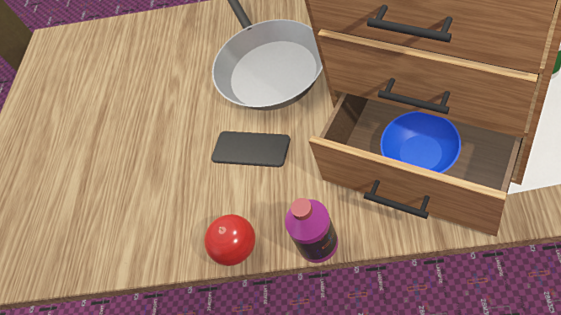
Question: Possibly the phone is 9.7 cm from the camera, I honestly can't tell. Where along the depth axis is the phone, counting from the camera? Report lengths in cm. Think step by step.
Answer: Physical size ≈ 14.2 cm
Opposite edges: (215, 146), (286, 151)
Size in the image = √((286 - 215)² + (151 - 146)²) = 71 px
Focal length ≈ 510 px
Distance from the camera = focal length × physical size / size in the image = 510 × 14.2 / 71 = 102.0 cm
